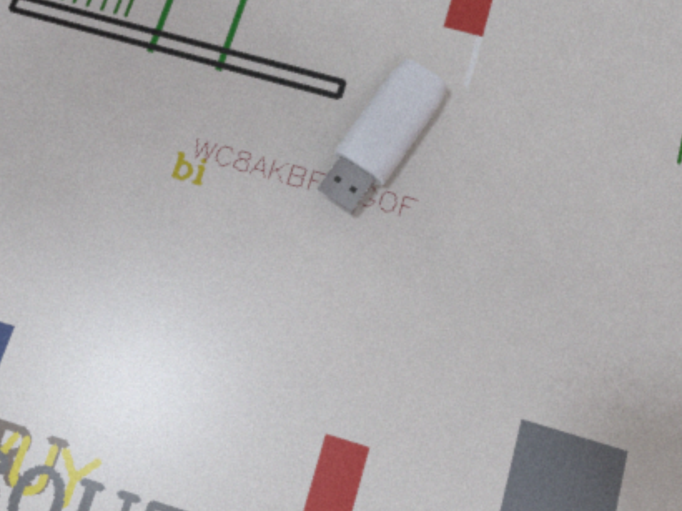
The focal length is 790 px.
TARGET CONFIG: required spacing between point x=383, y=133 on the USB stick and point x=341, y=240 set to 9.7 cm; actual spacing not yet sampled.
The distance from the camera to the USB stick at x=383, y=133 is 22.1 cm.
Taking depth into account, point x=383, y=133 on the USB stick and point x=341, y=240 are 3.2 cm apart.
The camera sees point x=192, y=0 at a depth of 24 cm.
